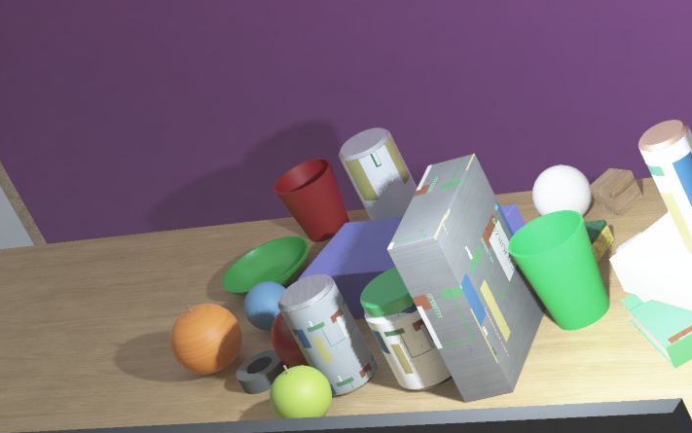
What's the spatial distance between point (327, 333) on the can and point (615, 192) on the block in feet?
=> 1.2 feet.
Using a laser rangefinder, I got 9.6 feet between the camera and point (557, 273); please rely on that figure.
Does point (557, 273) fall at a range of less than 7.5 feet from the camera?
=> No.
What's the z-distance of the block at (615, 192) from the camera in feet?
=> 10.3 feet.
